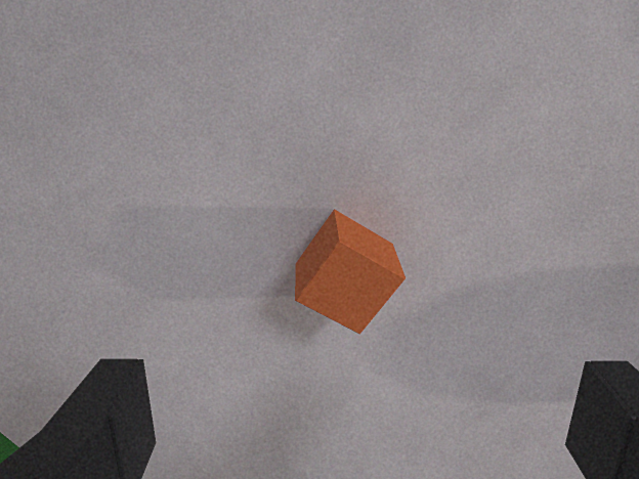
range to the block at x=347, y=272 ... 172 mm
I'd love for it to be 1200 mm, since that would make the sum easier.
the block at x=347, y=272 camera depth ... 172 mm
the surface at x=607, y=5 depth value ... 164 mm
